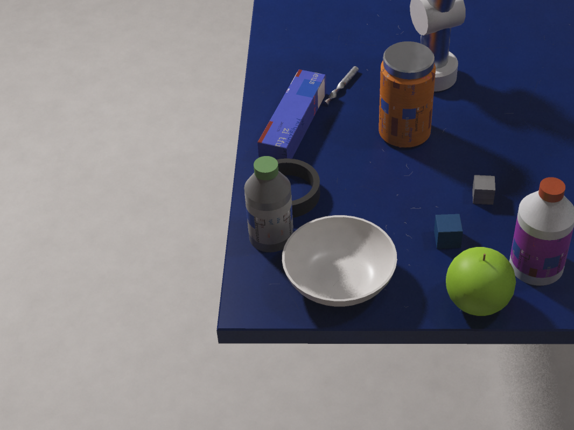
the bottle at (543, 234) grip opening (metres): 0.07
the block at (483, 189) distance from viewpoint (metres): 1.36
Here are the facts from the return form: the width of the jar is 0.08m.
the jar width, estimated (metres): 0.08
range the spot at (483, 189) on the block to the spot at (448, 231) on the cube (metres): 0.11
